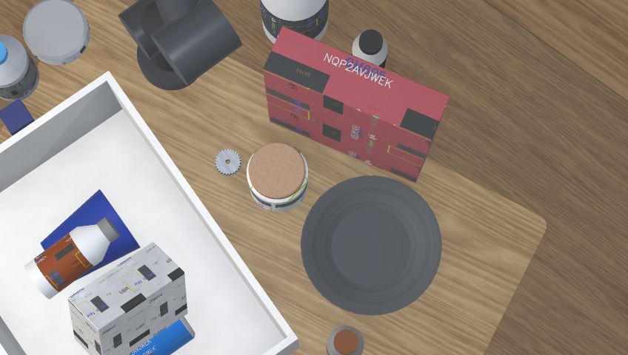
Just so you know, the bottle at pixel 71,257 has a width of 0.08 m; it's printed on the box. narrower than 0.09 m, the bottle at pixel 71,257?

yes

